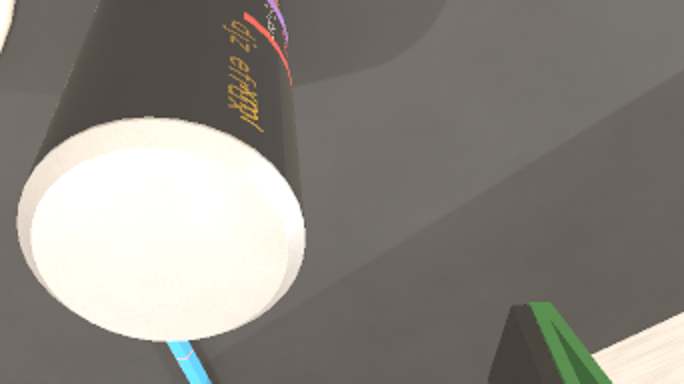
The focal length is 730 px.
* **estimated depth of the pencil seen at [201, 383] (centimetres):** 36
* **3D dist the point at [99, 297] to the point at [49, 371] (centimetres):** 23
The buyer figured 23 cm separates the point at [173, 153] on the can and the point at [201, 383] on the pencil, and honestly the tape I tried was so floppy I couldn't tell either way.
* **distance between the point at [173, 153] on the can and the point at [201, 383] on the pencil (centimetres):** 24
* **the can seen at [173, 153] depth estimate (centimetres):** 14
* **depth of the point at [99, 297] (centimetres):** 17
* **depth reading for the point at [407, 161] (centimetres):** 30
